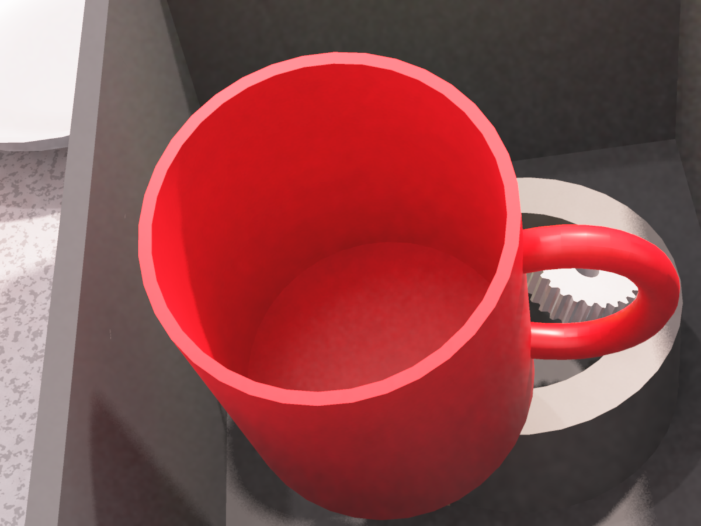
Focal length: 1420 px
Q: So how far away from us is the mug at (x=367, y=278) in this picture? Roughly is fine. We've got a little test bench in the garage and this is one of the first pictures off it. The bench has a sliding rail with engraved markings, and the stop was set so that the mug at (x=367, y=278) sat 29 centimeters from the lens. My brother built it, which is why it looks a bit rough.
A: 29 centimeters
